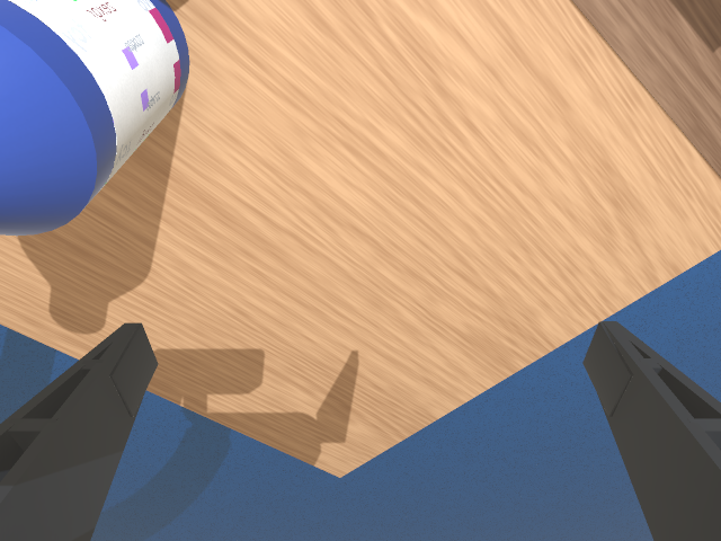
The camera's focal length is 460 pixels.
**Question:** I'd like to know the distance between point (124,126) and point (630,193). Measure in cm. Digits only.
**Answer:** 25.1

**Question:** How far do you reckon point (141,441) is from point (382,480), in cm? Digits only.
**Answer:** 92.8

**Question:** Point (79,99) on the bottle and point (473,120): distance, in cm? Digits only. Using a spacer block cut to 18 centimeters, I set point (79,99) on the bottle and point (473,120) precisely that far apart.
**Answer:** 18

